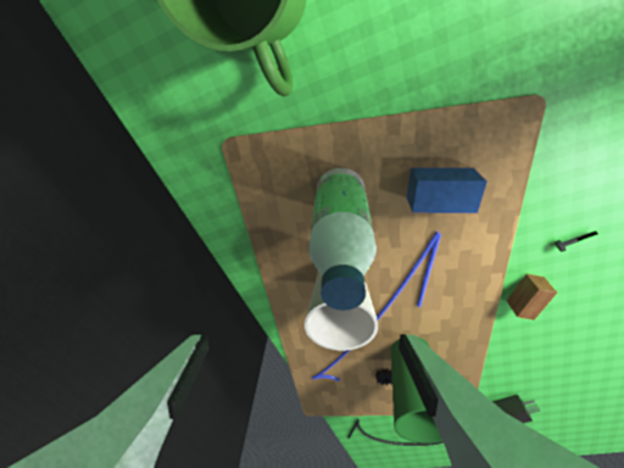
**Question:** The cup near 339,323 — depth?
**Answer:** 14 inches

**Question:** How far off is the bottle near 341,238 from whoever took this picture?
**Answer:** 9 inches

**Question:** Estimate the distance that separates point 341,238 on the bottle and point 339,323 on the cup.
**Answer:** 7 inches

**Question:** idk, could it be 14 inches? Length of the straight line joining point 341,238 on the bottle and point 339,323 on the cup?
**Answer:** 7 inches

